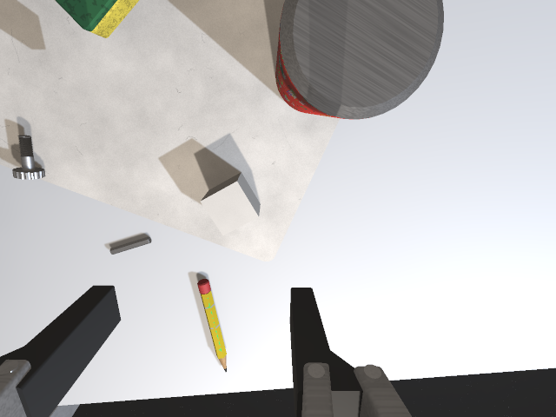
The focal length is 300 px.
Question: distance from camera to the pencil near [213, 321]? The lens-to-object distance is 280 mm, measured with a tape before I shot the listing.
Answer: 280 mm.

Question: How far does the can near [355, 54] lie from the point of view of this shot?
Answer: Approx. 95 mm.

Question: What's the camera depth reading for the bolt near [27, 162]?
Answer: Approx. 225 mm.

